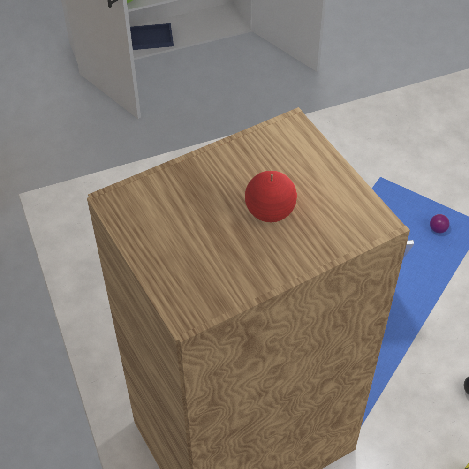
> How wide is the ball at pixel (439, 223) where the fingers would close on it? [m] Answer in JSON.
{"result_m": 0.04}
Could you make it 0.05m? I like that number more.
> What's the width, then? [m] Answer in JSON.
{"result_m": 0.04}
